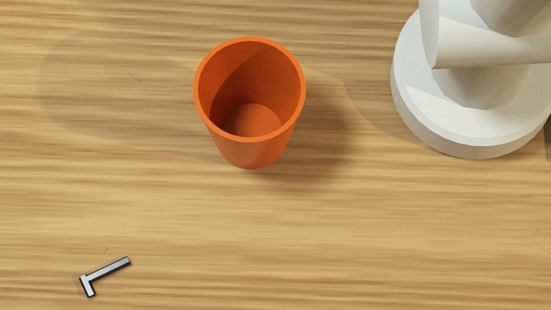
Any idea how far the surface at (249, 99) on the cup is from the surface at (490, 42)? That's roughly 20.2 centimetres.
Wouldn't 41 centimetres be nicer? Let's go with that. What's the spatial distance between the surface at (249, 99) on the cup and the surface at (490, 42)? Roughly 20.2 centimetres in a straight line.
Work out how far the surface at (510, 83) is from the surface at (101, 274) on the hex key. Roughly 28 centimetres in a straight line.
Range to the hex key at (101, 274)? Looks like 86.4 centimetres.
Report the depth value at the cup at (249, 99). Depth: 89.6 centimetres.
